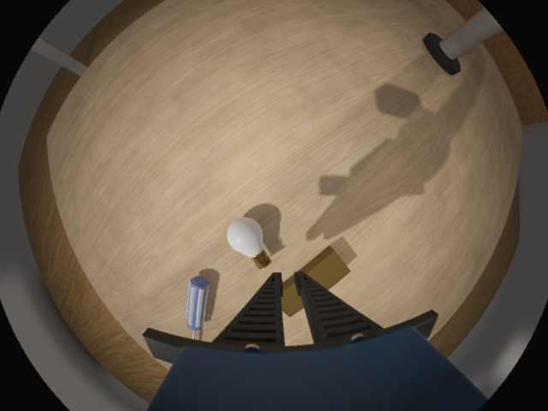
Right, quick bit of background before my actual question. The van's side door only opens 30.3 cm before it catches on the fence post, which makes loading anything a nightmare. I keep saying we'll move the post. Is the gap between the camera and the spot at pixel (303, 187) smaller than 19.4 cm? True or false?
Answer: true
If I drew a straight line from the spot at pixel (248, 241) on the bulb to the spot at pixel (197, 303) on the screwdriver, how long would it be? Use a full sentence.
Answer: The distance from the spot at pixel (248, 241) on the bulb to the spot at pixel (197, 303) on the screwdriver is 8.8 cm.
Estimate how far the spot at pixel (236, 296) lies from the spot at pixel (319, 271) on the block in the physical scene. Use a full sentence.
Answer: In the real scene, the spot at pixel (319, 271) on the block and the spot at pixel (236, 296) are separated by 8.6 cm, point to point.
